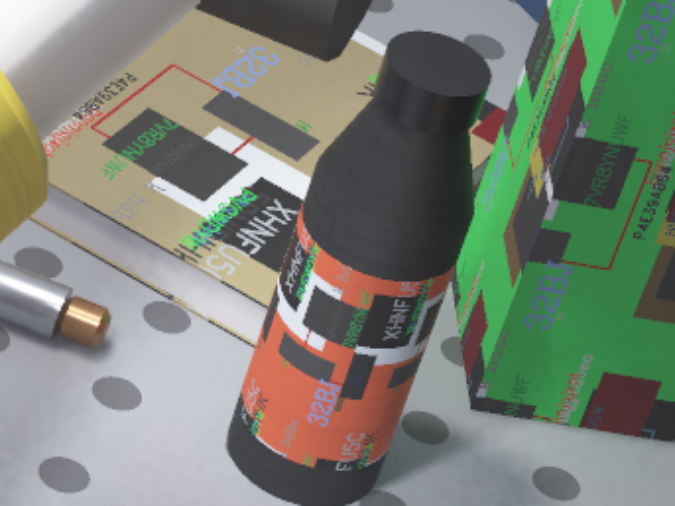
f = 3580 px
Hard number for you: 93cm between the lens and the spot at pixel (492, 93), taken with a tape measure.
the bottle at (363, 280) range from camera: 74.4cm
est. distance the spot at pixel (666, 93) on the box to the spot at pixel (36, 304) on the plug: 14.7cm
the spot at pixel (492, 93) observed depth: 93cm
